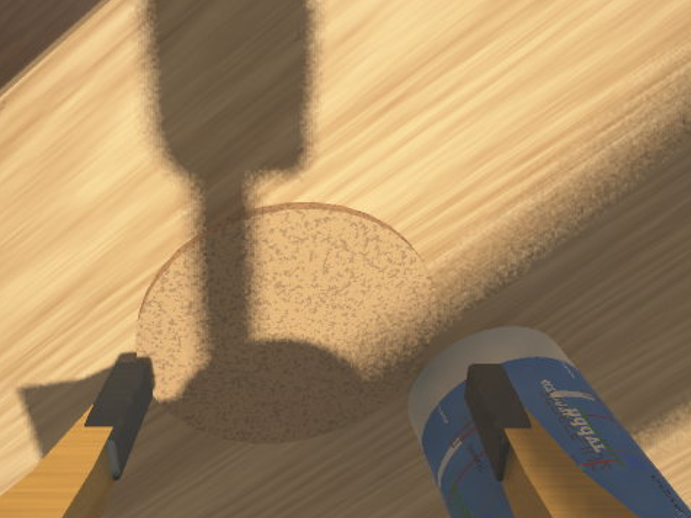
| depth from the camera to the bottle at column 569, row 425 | 6.4 inches. |
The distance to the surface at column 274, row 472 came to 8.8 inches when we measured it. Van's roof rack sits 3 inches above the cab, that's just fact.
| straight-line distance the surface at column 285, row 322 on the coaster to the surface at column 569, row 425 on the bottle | 3.5 inches. |
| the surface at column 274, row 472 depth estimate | 8.8 inches. |
